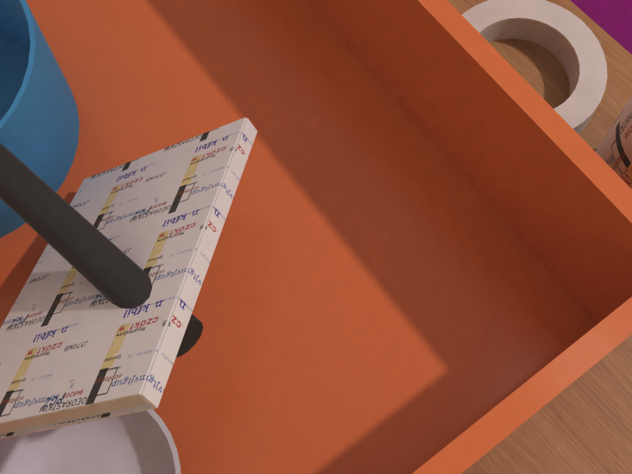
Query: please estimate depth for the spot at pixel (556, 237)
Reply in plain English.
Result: Roughly 473 millimetres from the viewpoint.
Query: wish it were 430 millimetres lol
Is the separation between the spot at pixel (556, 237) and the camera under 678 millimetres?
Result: yes
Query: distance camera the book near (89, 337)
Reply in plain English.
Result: 386 millimetres, roughly.
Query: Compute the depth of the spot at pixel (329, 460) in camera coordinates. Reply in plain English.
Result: Roughly 472 millimetres from the viewpoint.
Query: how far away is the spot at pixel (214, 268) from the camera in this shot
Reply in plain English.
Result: 517 millimetres, roughly.
